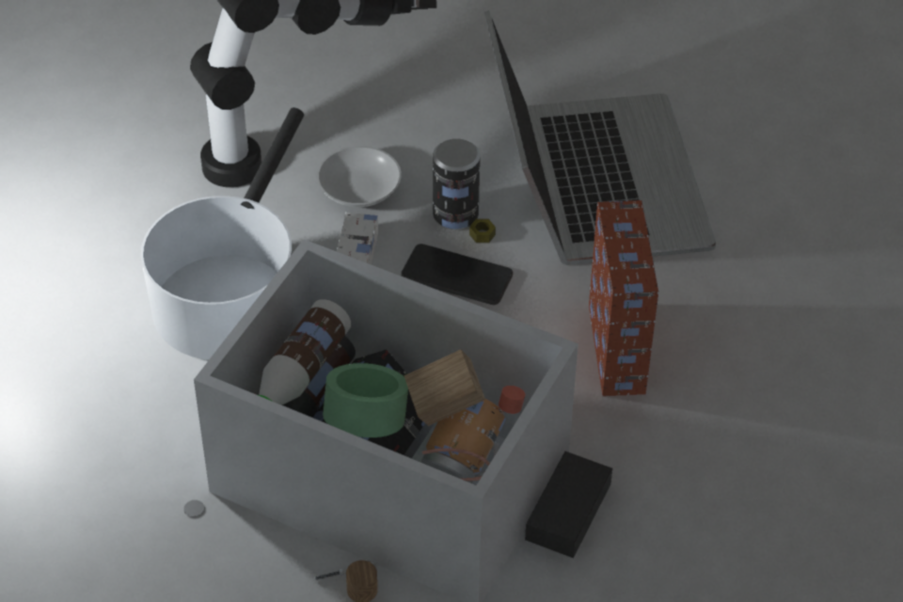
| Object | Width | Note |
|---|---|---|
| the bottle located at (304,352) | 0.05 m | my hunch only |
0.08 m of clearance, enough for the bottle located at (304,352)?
yes

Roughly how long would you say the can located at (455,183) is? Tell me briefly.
Around 0.13 m, longest side.

